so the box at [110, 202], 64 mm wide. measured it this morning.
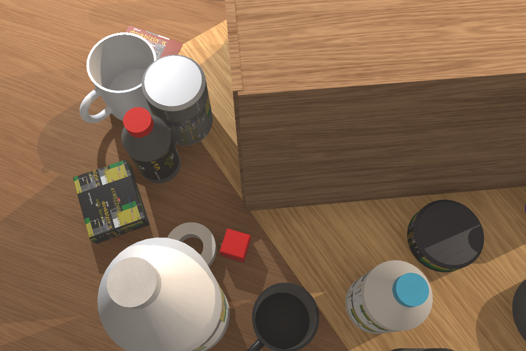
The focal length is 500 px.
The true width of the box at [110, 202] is 64 mm.
